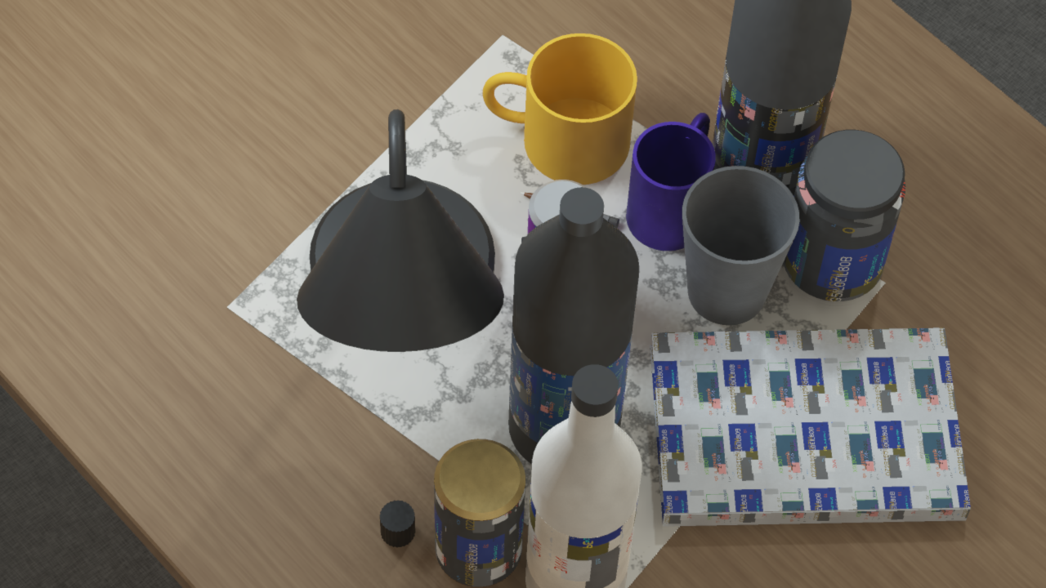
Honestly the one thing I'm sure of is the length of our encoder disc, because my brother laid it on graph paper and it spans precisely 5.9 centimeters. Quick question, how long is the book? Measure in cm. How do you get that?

Depth ≈ 188.5 cm
Edges: (656, 429), (958, 423)
Span in pixels = √((958 - 656)² + (429 - 423)²) = 302 px
Focal length ≈ 2430 px
Physical span = depth · span in pixels / focal length = 188.5 · 302 / 2430 = 23.4 cm
